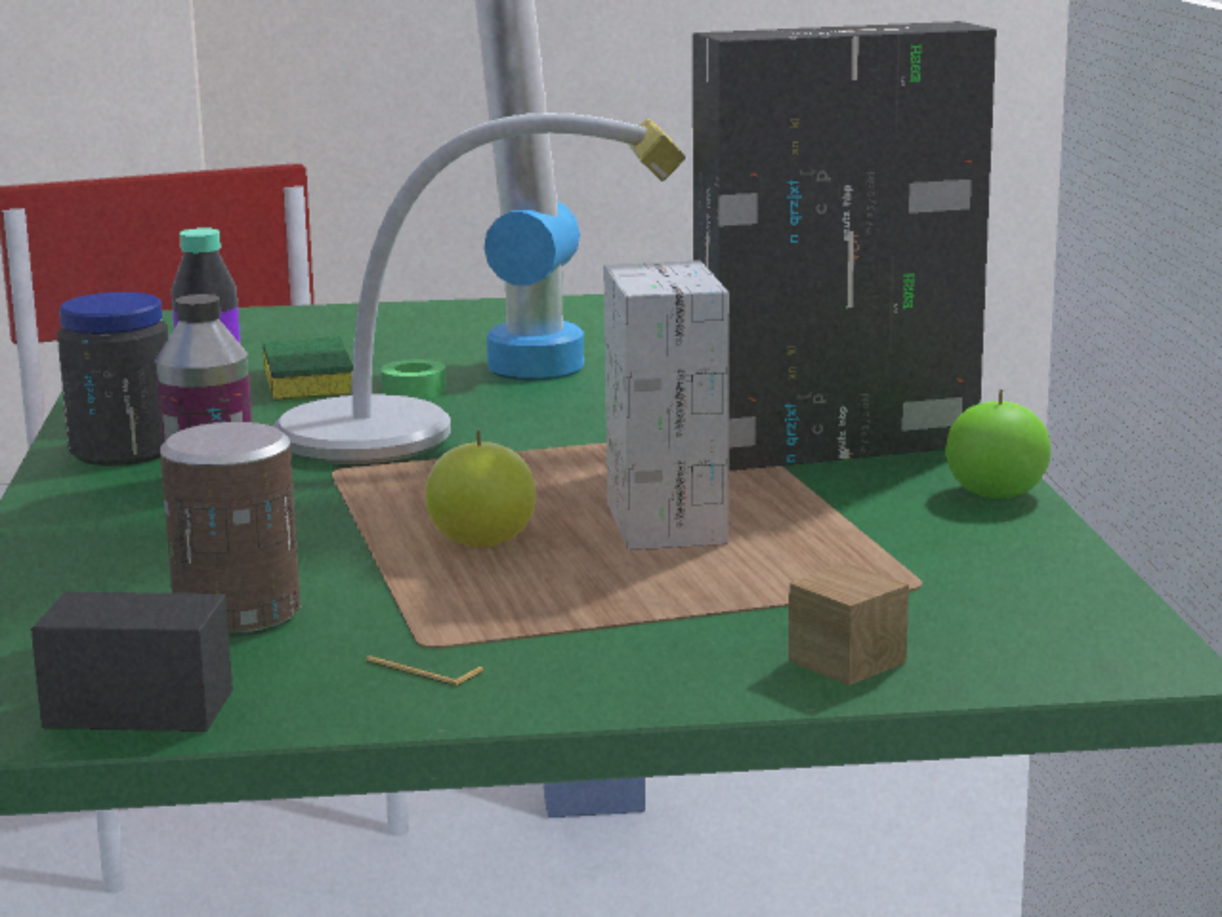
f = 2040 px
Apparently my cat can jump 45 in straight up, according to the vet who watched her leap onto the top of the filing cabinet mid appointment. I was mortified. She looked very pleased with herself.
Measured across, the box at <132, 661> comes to 3.9 in.
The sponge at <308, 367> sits 65.4 in from the camera.
